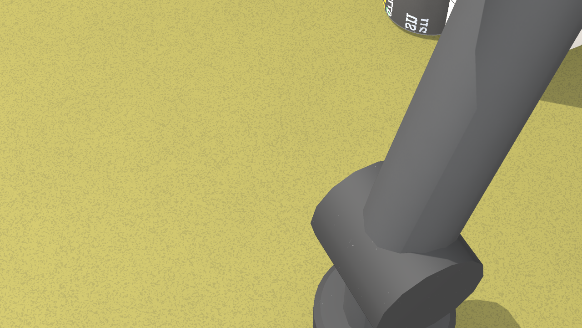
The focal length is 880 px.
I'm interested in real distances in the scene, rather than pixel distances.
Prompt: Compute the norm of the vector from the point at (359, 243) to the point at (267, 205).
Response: Approx. 0.171 metres

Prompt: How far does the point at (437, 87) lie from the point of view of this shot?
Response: Approx. 0.376 metres

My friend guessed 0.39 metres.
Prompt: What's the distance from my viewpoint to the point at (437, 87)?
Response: Approx. 0.376 metres

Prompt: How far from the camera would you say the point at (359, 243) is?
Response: Approx. 0.451 metres

